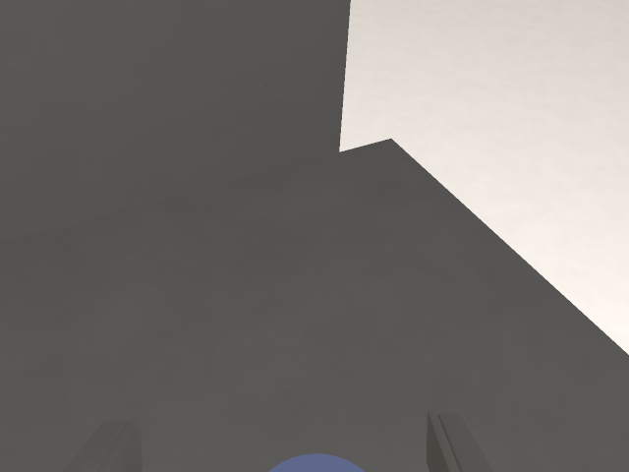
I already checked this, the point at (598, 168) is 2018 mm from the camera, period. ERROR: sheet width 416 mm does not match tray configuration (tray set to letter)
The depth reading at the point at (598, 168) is 2018 mm.
